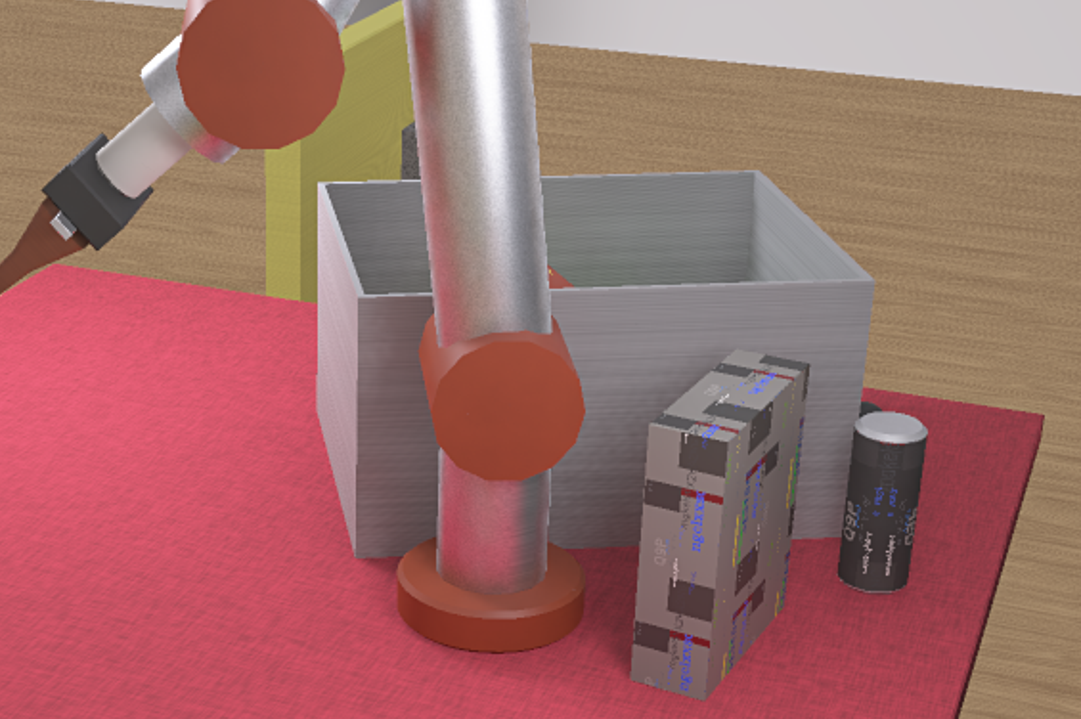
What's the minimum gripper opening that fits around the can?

0.05 m.

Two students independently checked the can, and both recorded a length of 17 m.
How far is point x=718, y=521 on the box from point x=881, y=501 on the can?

0.23 m.

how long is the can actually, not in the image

I think there's been a mix-up: it looks like 0.14 m, not 17 m.

